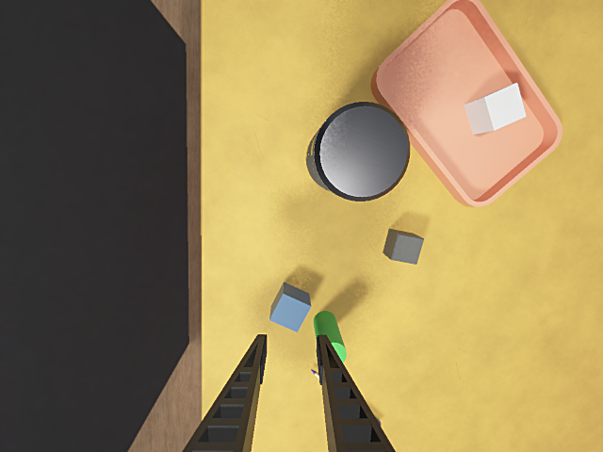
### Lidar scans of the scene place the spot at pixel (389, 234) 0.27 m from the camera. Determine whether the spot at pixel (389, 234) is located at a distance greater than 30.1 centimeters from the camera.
No.

